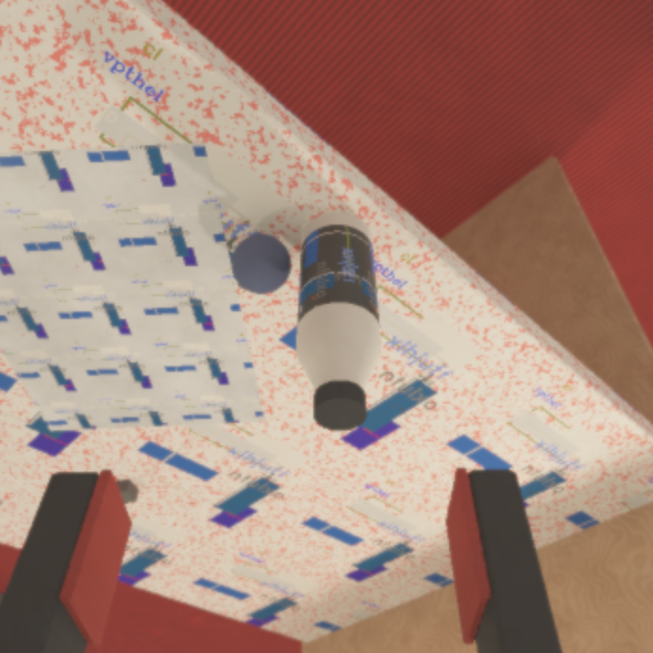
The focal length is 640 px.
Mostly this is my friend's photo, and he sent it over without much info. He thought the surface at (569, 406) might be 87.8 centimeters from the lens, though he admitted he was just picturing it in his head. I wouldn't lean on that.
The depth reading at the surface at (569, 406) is 60.4 centimeters.
